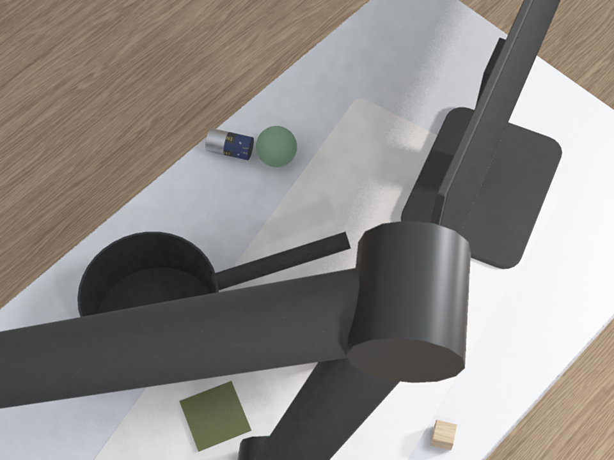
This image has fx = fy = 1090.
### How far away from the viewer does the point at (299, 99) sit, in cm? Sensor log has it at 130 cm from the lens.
130 cm

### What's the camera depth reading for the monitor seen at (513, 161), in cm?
125 cm

